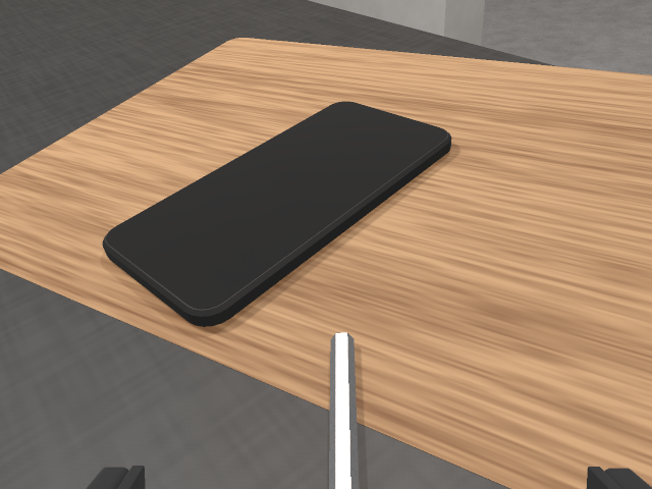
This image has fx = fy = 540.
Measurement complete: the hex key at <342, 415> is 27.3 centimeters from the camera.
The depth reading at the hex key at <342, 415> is 27.3 centimeters.
